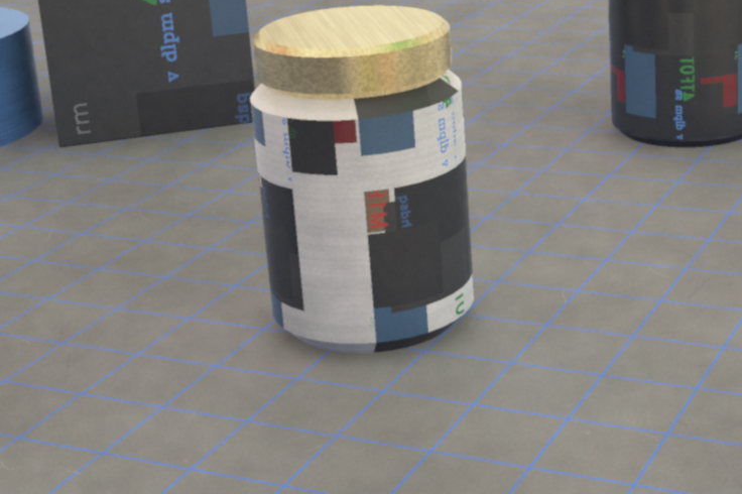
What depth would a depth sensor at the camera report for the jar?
Around 0.458 m.
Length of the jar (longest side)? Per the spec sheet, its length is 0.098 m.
0.098 m.
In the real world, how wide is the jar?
Around 0.057 m.
